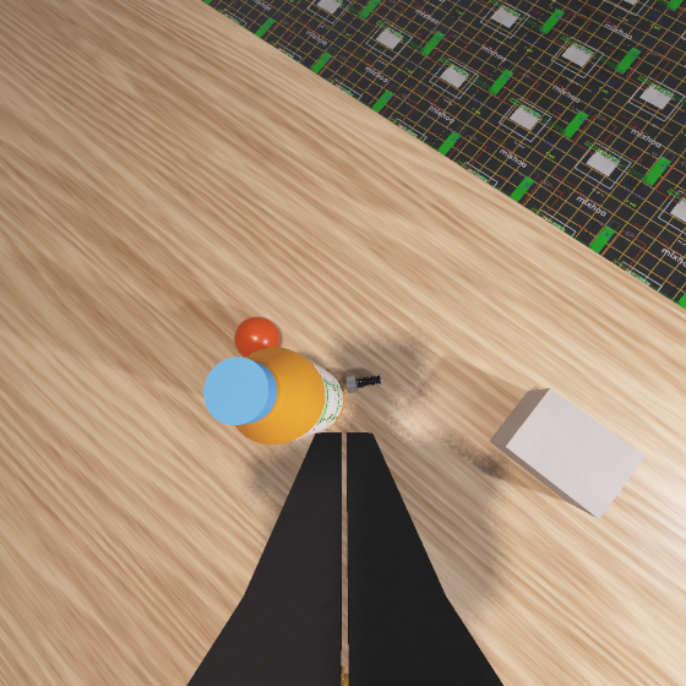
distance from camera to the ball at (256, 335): 32 cm
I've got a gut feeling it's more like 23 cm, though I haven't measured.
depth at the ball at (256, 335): 32 cm
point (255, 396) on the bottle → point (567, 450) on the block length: 23 cm
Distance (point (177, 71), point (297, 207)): 22 cm
